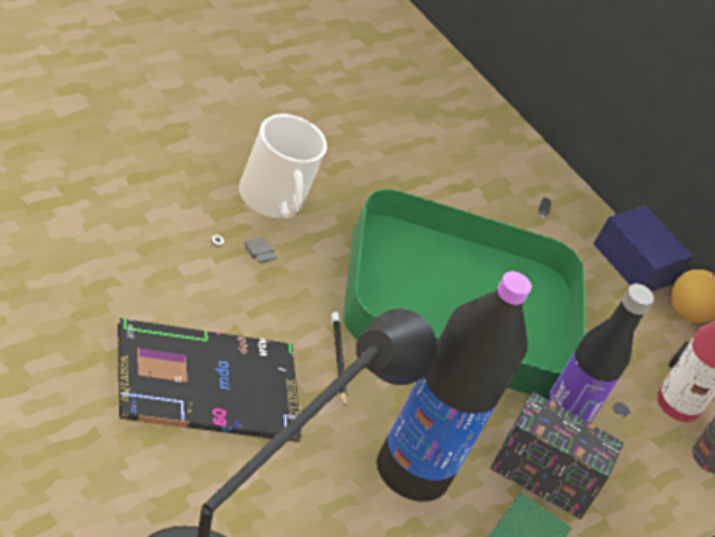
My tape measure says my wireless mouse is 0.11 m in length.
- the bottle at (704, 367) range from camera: 2.24 m
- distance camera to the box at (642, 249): 2.43 m
